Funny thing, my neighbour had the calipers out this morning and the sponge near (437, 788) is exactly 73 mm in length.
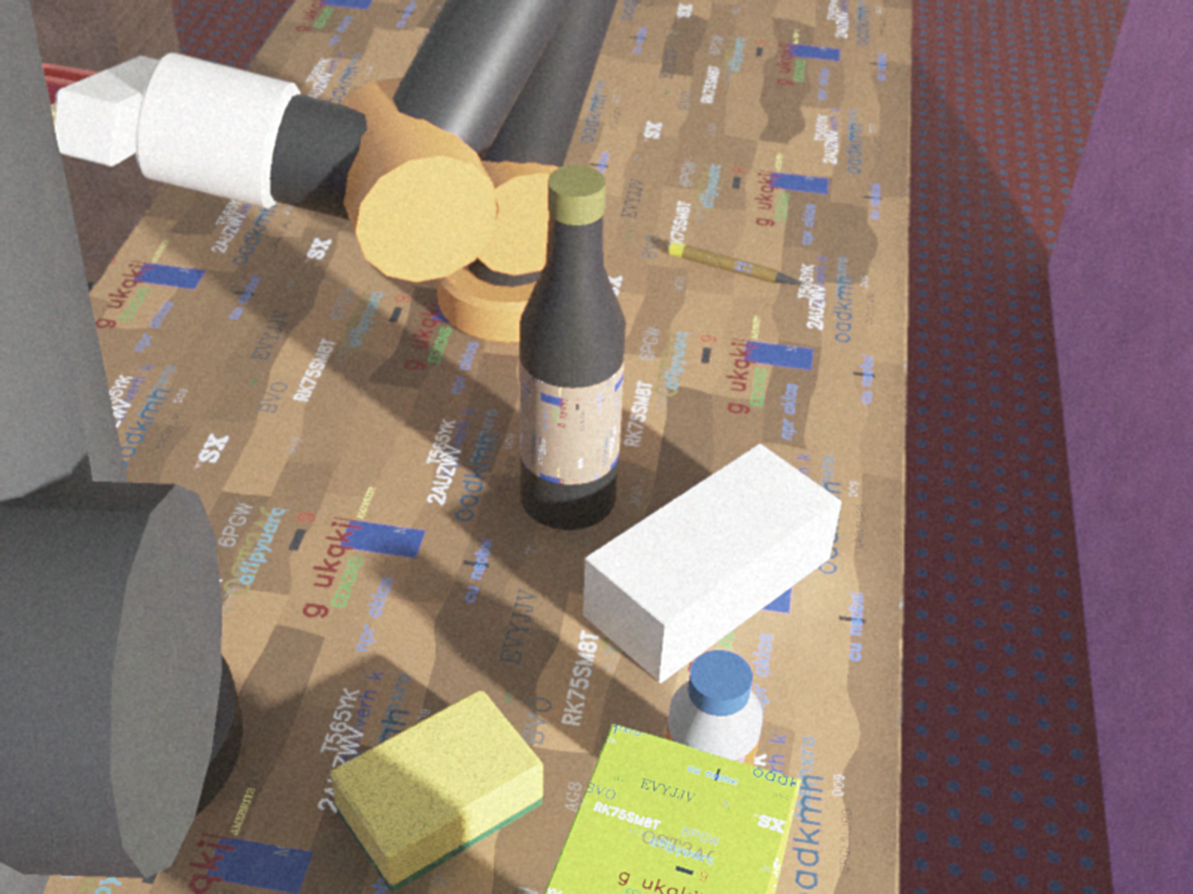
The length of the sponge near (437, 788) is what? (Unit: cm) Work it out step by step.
Physical size = 7.3 cm (as stated)
No estimate is needed, so the answer is 7.3 cm.
